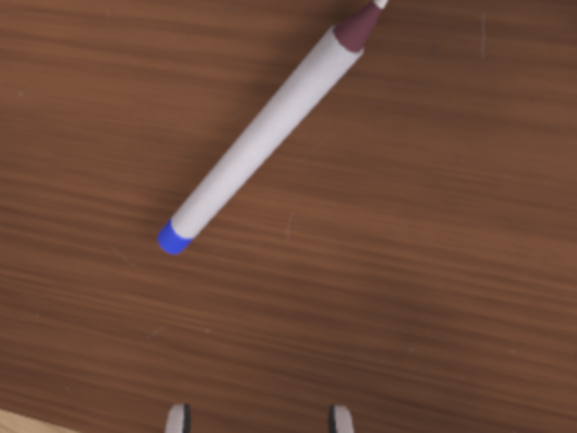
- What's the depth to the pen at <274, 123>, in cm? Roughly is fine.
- 15 centimetres
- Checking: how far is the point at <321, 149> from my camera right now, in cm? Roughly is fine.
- 16 centimetres
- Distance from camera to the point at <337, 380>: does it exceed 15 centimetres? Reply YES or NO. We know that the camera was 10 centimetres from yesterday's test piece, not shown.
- YES
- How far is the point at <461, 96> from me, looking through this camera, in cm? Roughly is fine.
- 14 centimetres
